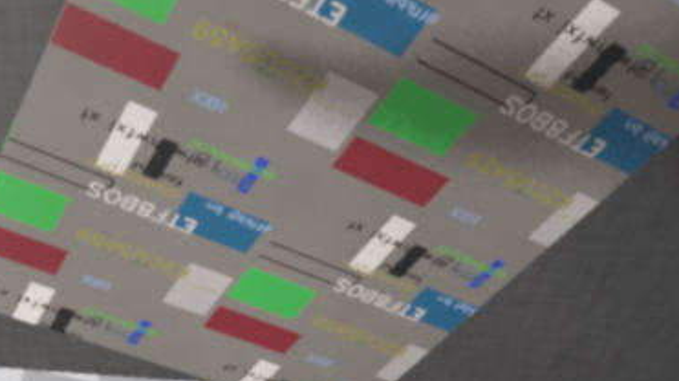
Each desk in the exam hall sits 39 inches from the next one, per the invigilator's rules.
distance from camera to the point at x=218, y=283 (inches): 10.7
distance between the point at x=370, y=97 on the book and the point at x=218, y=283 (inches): 3.5
